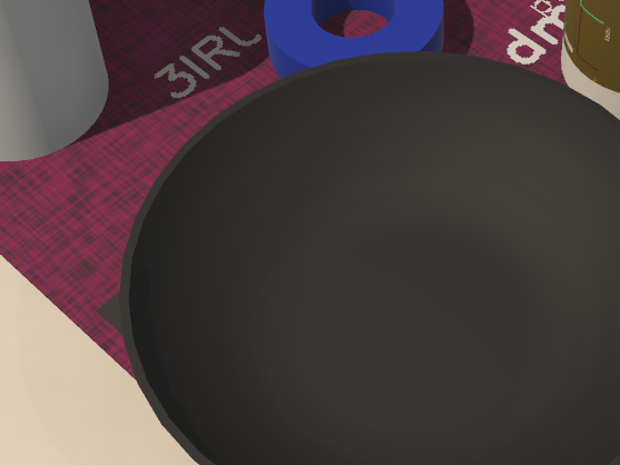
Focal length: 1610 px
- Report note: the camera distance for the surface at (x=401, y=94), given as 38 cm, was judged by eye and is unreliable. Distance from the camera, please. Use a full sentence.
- The depth at the surface at (x=401, y=94) is 56.4 cm.
